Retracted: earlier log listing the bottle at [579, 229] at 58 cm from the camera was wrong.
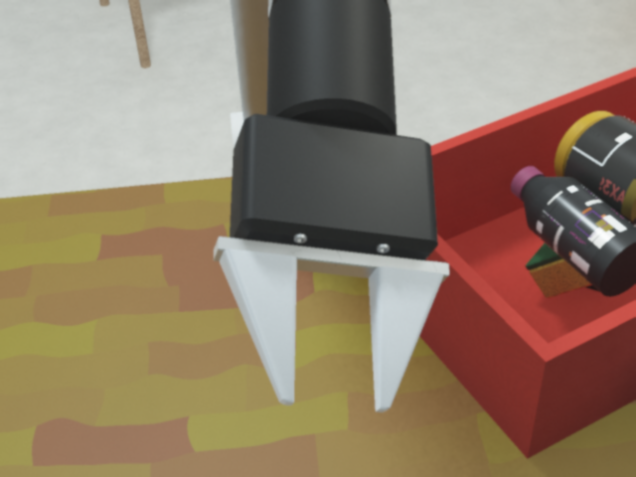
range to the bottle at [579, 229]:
77 cm
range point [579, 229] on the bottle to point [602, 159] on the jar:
8 cm
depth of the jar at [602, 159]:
81 cm
